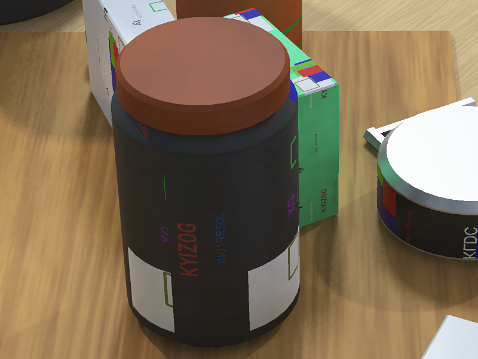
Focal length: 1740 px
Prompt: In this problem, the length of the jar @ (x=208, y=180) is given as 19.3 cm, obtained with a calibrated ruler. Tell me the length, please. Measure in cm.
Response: 19.3 cm

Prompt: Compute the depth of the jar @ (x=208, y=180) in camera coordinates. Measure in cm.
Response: 95.4 cm

